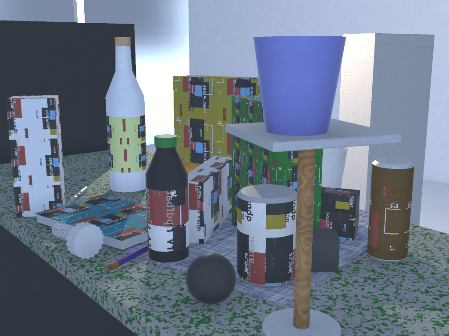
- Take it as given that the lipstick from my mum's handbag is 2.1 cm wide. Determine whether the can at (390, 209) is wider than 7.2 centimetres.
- No
